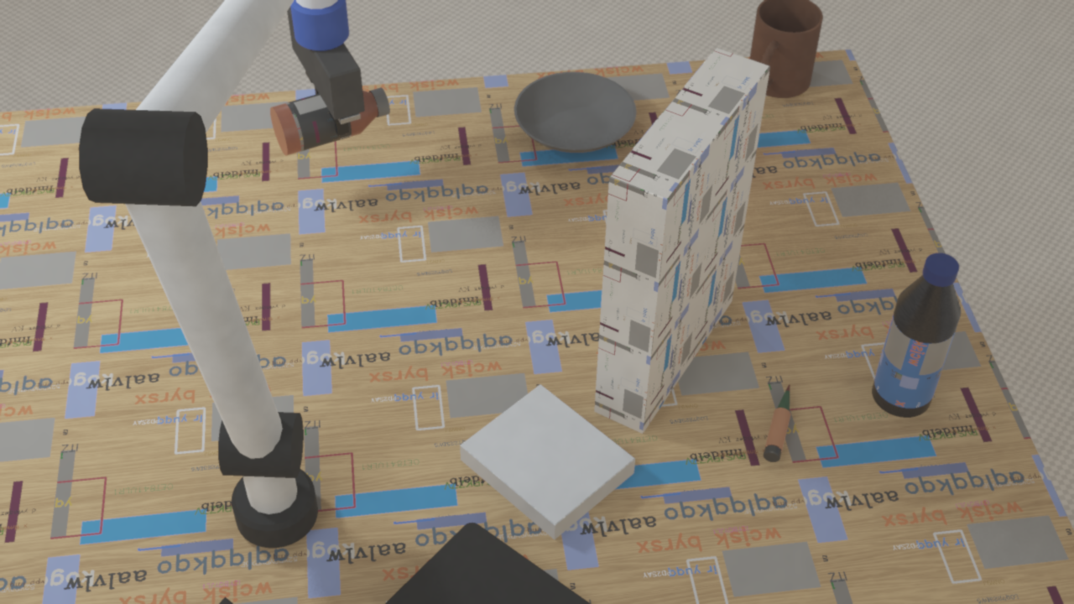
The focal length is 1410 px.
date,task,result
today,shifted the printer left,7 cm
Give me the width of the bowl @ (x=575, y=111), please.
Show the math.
Depth: about 165.4 cm
Opposite edges: (514, 111), (636, 111)
Size in the image = 636 - 514 = 122 px
Real size = depth * size in the image / focal length = 165.4 * 122 / 1410 = 14.3 cm
